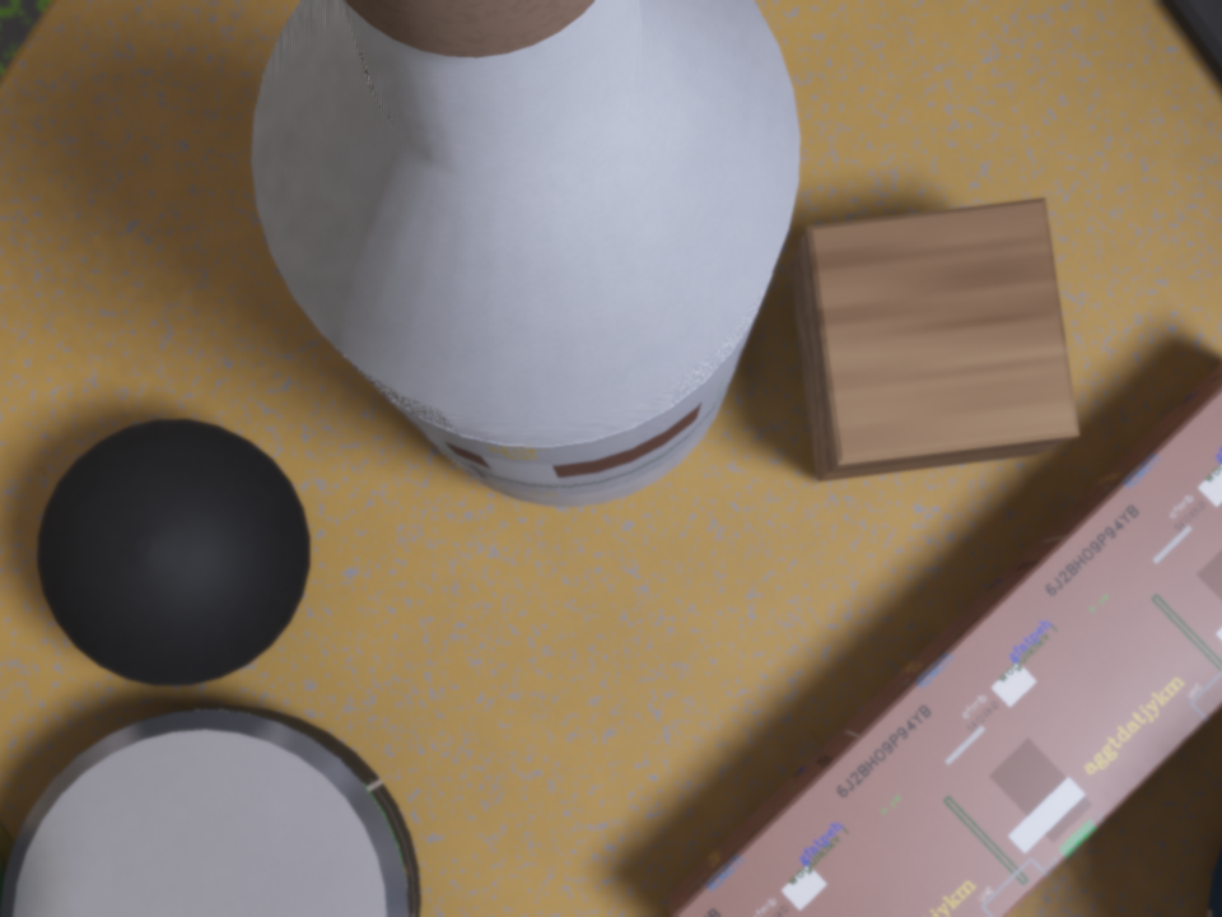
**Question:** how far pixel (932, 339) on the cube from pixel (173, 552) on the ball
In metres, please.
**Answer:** about 0.159 m

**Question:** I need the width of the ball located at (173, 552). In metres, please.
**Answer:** about 0.055 m

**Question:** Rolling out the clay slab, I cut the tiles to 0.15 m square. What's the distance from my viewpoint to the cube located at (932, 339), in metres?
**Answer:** about 0.422 m

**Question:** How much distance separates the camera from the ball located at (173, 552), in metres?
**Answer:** about 0.412 m

